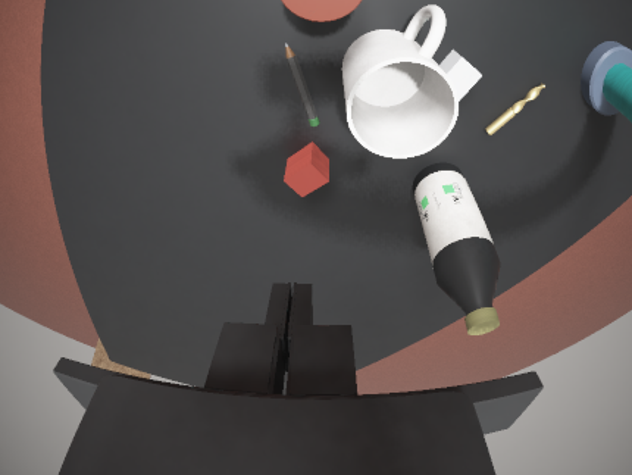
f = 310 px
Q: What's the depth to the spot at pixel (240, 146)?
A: 325 millimeters
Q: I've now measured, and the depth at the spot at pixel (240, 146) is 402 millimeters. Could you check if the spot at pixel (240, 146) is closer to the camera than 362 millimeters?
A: no
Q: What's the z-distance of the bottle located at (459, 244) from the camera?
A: 320 millimeters
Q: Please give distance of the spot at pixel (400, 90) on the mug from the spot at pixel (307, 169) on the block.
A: 147 millimeters
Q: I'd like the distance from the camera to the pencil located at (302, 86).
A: 324 millimeters
